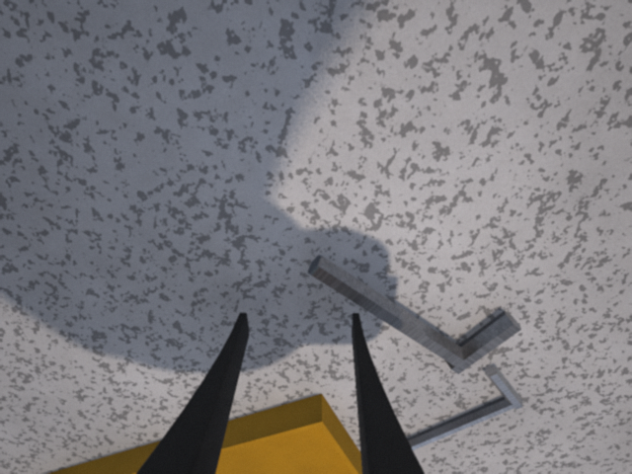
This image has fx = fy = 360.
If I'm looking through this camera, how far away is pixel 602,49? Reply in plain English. It's roughly 0.092 m from the lens.
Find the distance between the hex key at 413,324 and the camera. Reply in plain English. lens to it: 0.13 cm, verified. It looks closer to 0.129 m, so I'd double-check that 0.13 cm.
